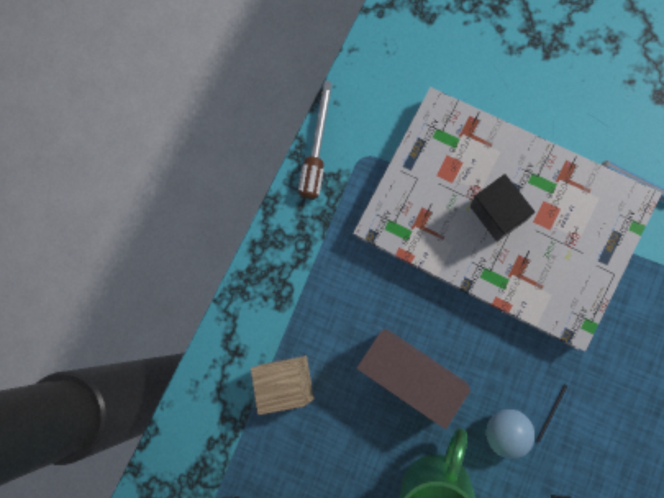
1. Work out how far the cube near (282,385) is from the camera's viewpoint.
~504 millimeters.
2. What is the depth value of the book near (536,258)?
~490 millimeters.
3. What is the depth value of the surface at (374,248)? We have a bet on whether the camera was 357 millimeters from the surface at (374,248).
~548 millimeters.
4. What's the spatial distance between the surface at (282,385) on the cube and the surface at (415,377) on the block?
~123 millimeters.
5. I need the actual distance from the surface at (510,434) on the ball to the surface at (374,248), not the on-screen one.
~215 millimeters.
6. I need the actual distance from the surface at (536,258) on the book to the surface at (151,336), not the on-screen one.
~993 millimeters.
